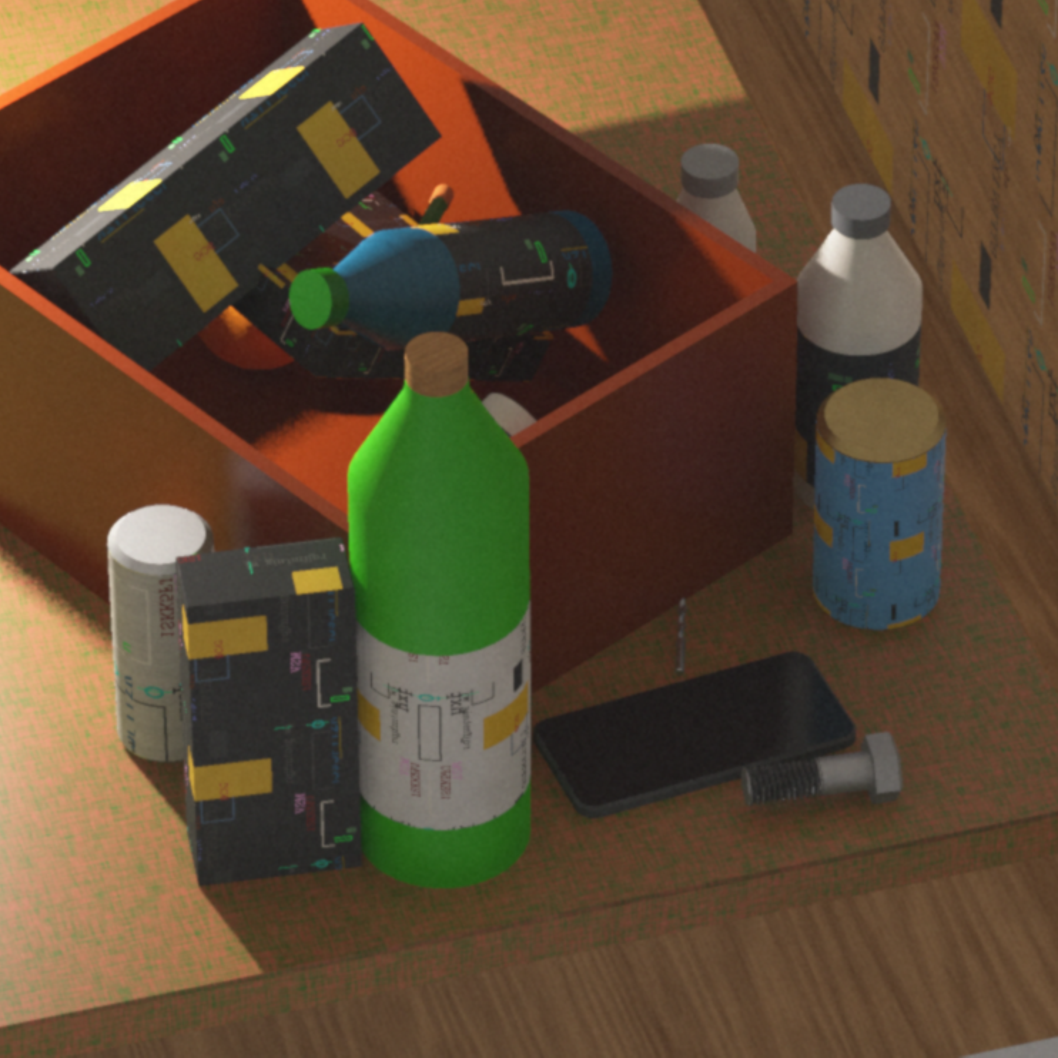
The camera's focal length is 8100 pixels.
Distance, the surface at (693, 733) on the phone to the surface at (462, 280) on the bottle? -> 0.26 m
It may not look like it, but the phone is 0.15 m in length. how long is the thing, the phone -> 0.15 m
